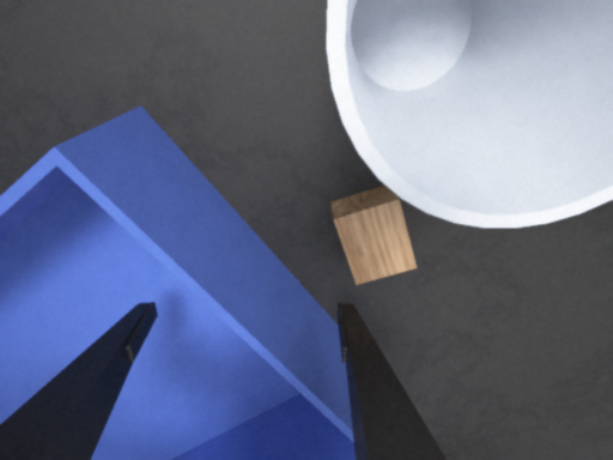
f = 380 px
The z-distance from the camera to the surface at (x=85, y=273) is 20.4 centimeters.
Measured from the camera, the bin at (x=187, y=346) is 22.9 centimeters away.
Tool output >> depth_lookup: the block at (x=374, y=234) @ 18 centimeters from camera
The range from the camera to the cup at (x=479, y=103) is 13.1 centimeters.
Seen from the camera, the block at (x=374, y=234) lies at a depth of 18 centimeters.
